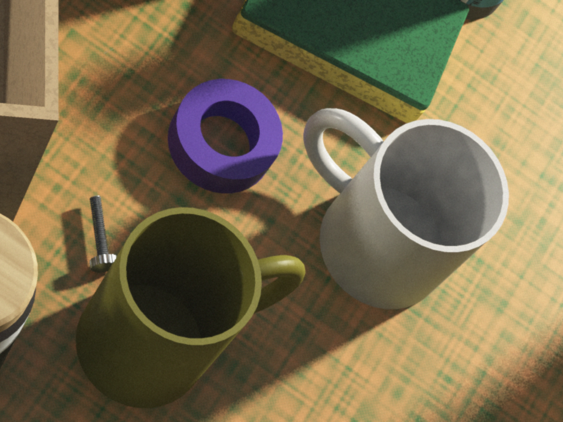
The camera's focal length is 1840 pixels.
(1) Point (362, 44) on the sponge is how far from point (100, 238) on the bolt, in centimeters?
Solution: 18.3 centimetres
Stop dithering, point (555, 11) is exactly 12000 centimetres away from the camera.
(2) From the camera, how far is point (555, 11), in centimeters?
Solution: That 12000 centimetres doesn't fit this picture. I'd estimate 106.4 centimetres.
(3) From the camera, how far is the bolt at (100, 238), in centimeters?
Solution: 91.5 centimetres
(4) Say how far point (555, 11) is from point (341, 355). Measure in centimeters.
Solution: 26 centimetres
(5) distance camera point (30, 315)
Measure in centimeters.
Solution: 89.8 centimetres
